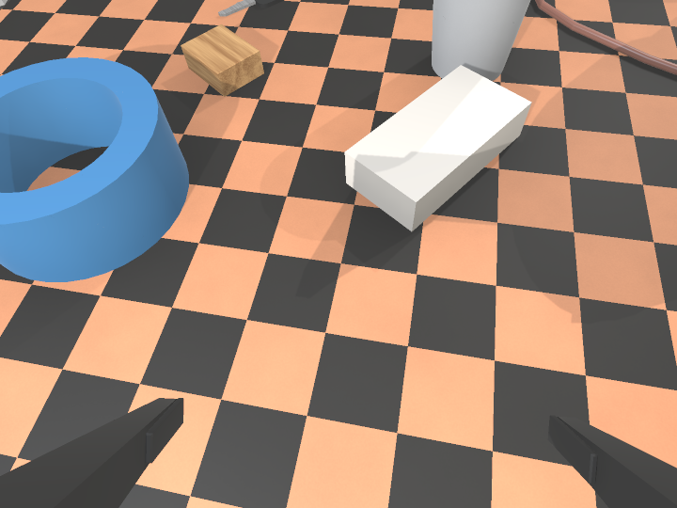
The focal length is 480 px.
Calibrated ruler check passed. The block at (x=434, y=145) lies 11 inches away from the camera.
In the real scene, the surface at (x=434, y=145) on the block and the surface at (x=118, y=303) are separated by 7.9 inches, point to point.
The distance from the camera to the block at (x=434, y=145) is 11 inches.
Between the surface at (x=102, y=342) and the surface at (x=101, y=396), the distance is 1.1 inches.
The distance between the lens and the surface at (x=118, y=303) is 10.4 inches.
